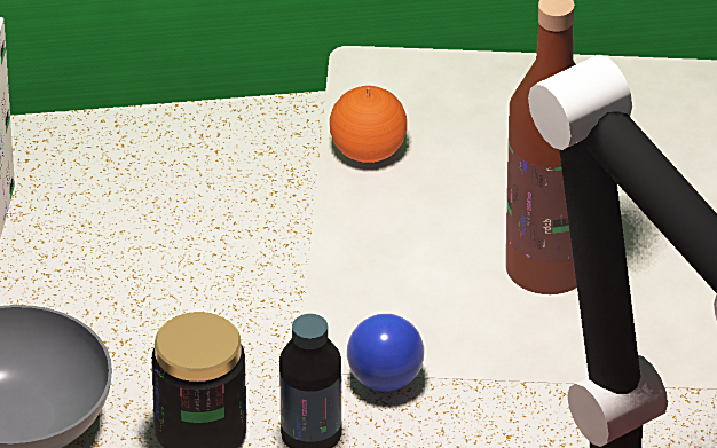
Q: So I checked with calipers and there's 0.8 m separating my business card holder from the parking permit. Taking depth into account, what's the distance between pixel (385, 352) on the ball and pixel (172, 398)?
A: In the real scene, pixel (385, 352) on the ball and pixel (172, 398) are separated by 0.19 m, point to point.
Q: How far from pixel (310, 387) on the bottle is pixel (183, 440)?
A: Between pixel (310, 387) on the bottle and pixel (183, 440), the distance is 0.12 m.
